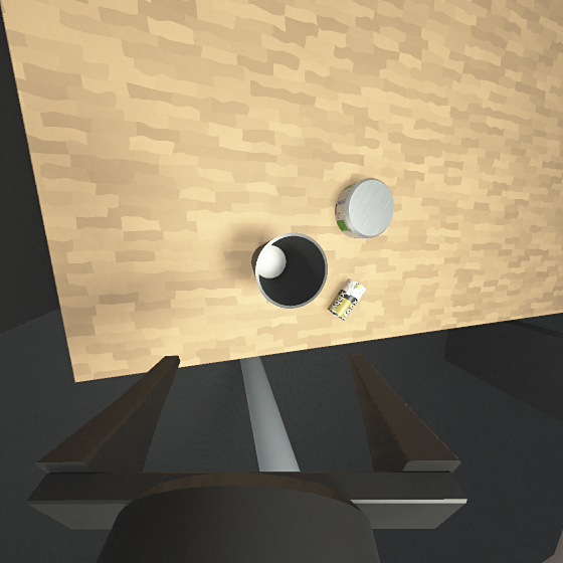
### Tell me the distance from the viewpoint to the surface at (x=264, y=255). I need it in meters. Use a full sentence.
The surface at (x=264, y=255) is at a depth of 0.305 meters.

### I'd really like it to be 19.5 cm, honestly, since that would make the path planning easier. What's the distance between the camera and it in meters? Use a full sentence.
Relative to the camera, the surface at (x=264, y=255) sits at a depth of 0.305 meters.

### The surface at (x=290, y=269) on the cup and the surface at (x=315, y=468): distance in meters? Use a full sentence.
The segment joining the surface at (x=290, y=269) on the cup and the surface at (x=315, y=468) has a length of 1.756 meters.

